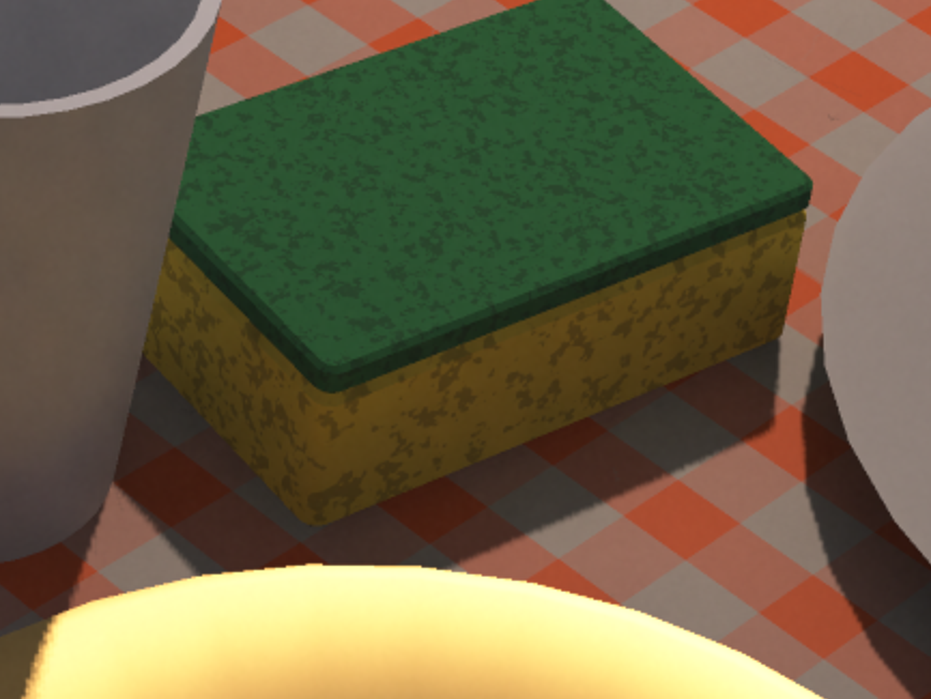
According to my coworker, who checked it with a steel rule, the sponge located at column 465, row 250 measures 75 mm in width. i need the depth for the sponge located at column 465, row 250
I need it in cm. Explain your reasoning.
True size ≈ 7.5 cm (as stated)
Endpoints: (389, 51), (545, 431)
Size in the image = √((545 − 389)² + (431 − 51)²) = 411 px
Focal length ≈ 4050 px
Depth = focal length × true size ÷ size in the image = 4050 × 7.5 ÷ 411 = 73.9 cm
